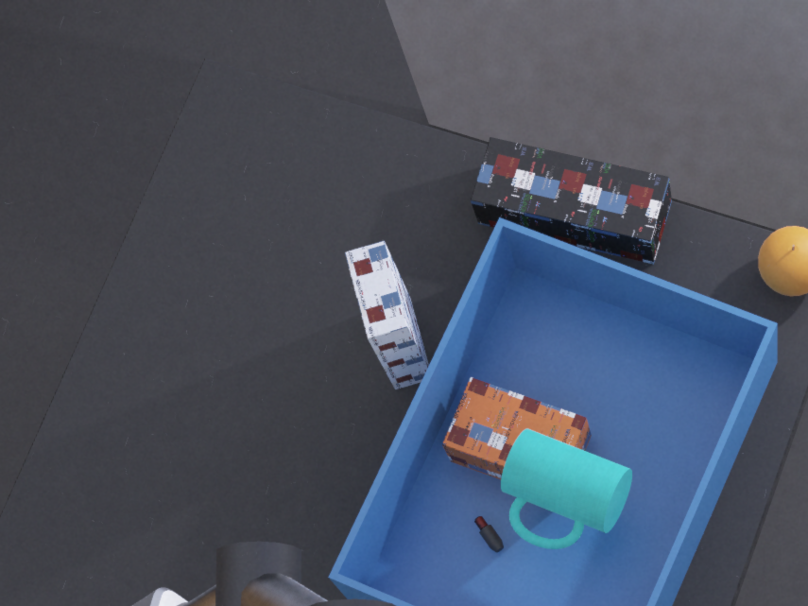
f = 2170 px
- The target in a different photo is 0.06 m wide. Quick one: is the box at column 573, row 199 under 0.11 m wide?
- yes
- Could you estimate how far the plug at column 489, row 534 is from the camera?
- The z-distance from the camera to the plug at column 489, row 534 is 2.19 m.
